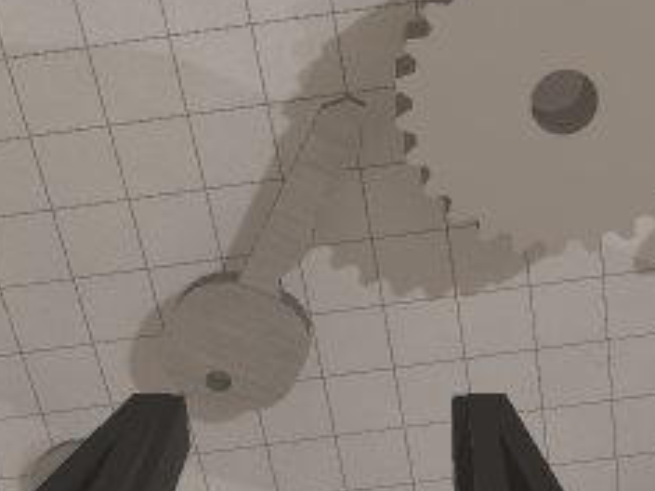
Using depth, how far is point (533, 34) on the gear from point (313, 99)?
0.034 m
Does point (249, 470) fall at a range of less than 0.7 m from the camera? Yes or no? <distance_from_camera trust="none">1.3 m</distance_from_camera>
yes
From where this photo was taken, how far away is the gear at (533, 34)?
0.118 m
